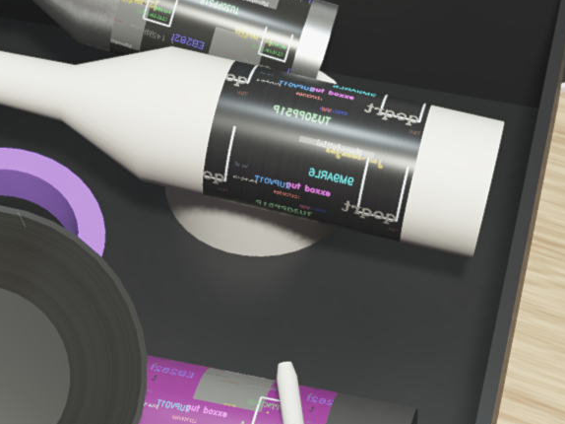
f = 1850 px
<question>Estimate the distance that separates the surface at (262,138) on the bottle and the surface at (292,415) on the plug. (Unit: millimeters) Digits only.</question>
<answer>165</answer>
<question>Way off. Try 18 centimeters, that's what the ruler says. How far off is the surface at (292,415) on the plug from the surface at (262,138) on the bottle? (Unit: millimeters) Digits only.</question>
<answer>180</answer>
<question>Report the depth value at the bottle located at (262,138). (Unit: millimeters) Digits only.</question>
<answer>1065</answer>
